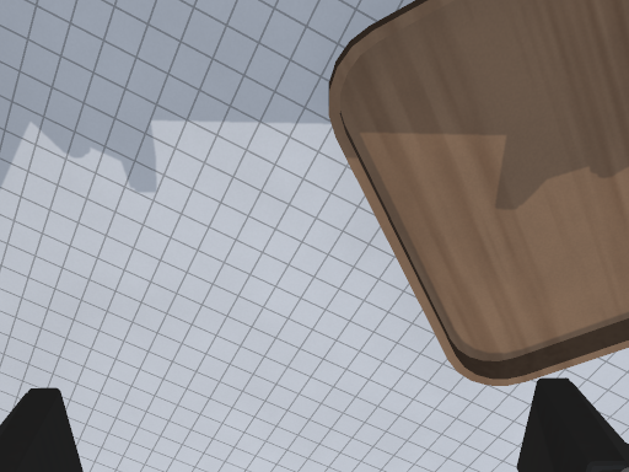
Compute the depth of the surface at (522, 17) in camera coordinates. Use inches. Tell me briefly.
Roughly 5.7 inches from the viewpoint.
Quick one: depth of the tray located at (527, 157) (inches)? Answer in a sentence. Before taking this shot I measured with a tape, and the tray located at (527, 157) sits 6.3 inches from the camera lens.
You said it's 6.3 inches.
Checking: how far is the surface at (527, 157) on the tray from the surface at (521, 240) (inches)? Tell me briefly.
1 inch
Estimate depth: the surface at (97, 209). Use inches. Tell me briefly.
6.8 inches.
